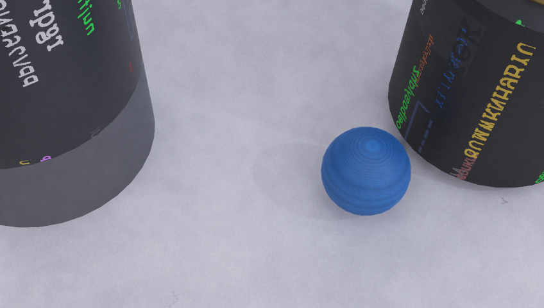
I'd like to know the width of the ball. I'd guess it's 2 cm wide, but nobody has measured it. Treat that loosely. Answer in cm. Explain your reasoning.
Distance ≈ 22.6 cm
Opposite edges: (334, 202), (397, 139)
Apparent size = sqrt((397 - 334)^2 + (202 - 139)^2) = 89 px
Focal length ≈ 630 px
True size = distance * apparent size / focal length = 22.6 * 89 / 630 = 3.2 cm
